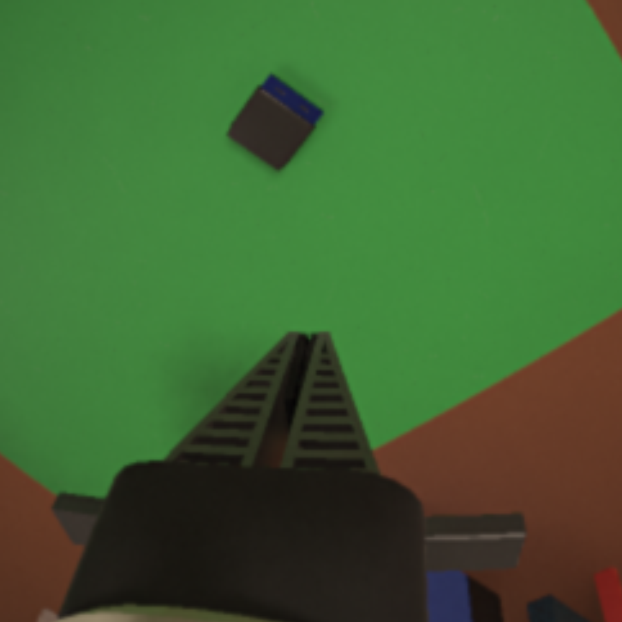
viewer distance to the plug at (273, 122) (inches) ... 11.4
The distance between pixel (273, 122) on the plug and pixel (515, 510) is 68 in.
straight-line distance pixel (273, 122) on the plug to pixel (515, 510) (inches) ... 68
